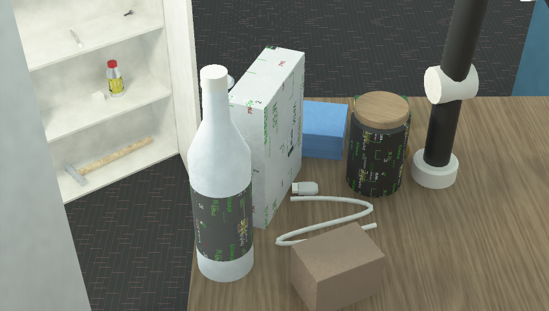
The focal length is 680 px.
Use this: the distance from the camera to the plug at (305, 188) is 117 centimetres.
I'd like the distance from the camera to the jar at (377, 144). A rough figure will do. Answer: 109 centimetres
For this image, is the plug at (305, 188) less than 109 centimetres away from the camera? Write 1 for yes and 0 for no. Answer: 0
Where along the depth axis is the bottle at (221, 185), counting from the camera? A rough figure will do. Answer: 90 centimetres
